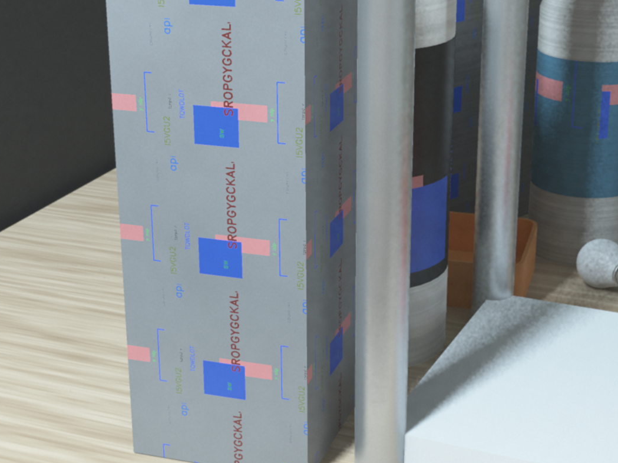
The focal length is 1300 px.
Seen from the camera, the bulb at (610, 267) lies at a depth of 0.67 m.
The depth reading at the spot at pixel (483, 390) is 0.55 m.
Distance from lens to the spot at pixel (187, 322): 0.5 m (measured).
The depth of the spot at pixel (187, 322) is 0.5 m.
